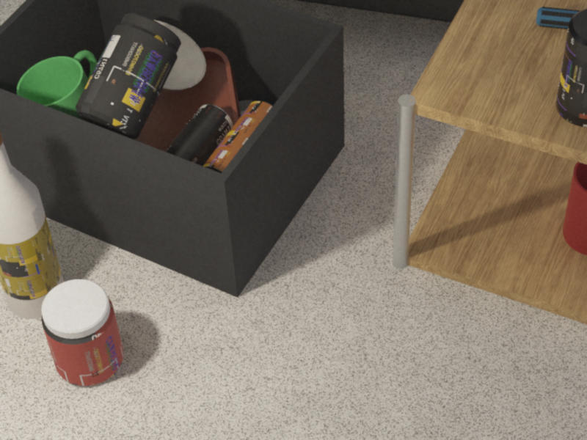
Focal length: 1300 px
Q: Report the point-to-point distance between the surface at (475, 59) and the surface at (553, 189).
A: roughly 0.31 m
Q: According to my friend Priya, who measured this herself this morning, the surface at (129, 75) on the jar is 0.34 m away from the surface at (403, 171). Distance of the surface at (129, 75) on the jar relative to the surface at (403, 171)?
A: 0.34 m
